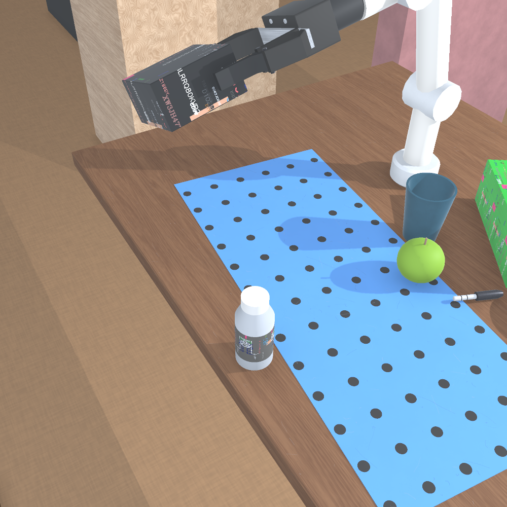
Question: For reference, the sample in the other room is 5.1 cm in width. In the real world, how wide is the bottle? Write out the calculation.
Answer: Distance ≈ 63.5 cm
Edges: (234, 328), (274, 328)
Apparent size = 274 - 234 = 40 px
Focal length ≈ 590 px
Physical size = distance * apparent size / focal length = 63.5 * 40 / 590 = 4.3 cm
